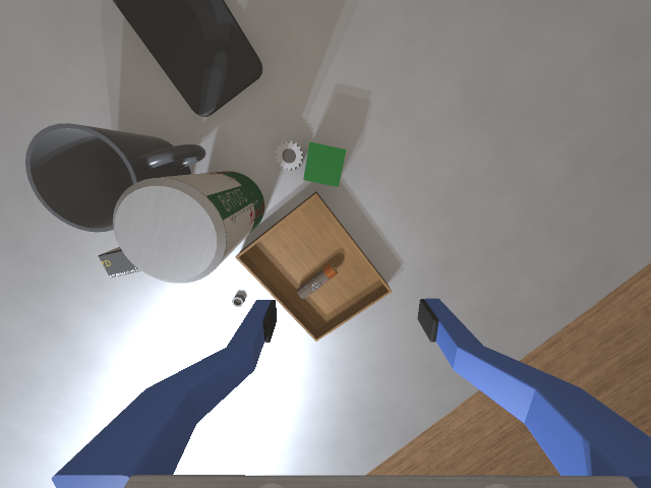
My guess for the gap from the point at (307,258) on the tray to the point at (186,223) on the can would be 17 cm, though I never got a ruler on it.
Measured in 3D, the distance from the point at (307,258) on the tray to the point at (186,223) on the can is 15.2 cm.
